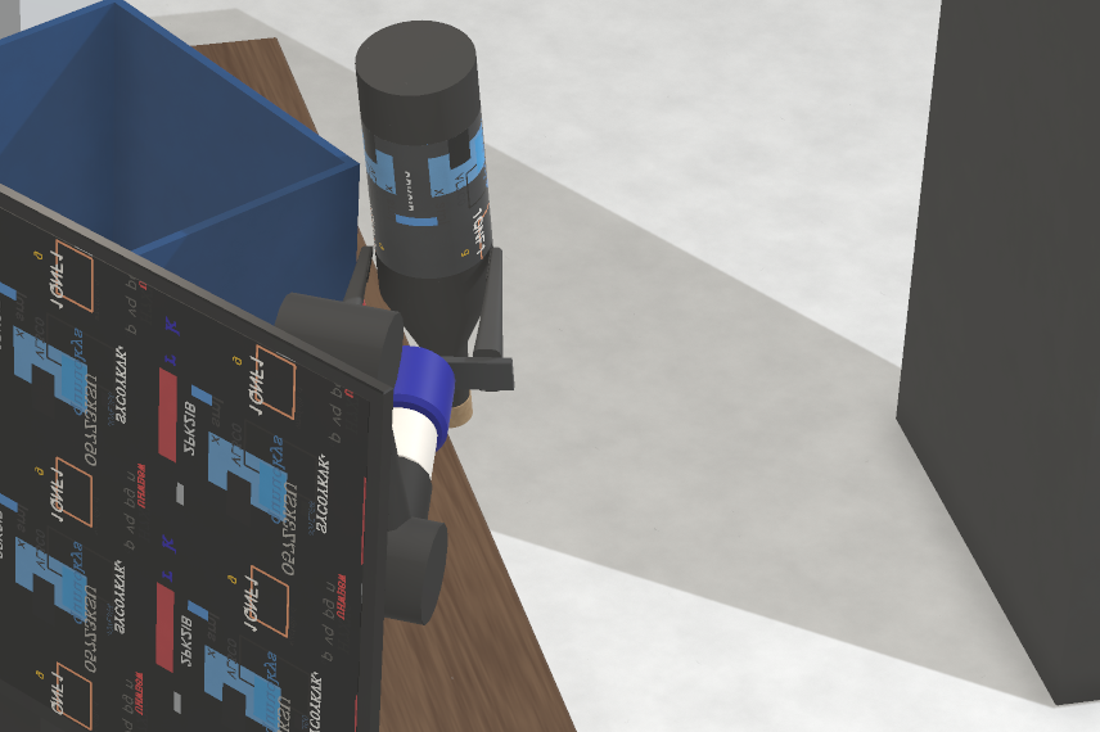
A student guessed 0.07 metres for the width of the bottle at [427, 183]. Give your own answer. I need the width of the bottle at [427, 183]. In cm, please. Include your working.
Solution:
Distance ≈ 324.5 cm
Edges: (369, 195), (487, 184)
Span in pixels = √((487 - 369)² + (195 - 184)²) = 119 px
Focal length ≈ 5130 px
True span = distance × span in pixels / focal length = 324.5 × 119 / 5130 = 7.5 cm
